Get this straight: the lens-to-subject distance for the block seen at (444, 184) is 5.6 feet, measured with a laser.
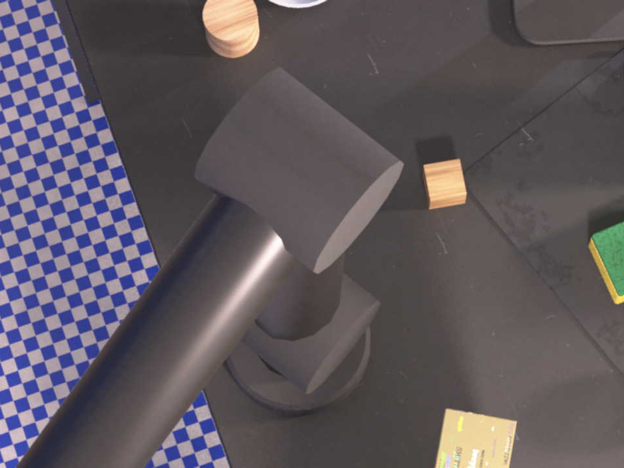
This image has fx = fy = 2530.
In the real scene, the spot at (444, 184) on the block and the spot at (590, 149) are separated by 0.4 feet, point to point.
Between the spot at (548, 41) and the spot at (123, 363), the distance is 1.7 feet.
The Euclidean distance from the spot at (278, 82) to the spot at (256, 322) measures 0.9 feet.
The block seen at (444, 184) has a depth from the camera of 5.6 feet.
